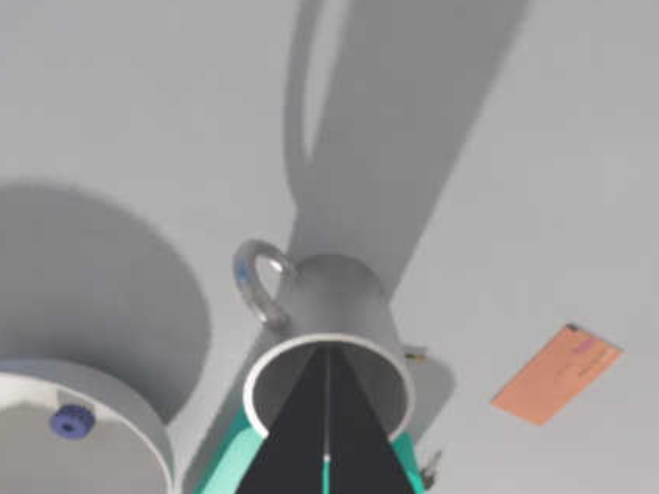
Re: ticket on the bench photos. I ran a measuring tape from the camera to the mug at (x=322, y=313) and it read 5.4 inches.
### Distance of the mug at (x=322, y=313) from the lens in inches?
5.4 inches

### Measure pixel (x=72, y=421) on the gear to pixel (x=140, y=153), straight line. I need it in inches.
8.6 inches

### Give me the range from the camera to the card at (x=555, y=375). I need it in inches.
9.2 inches

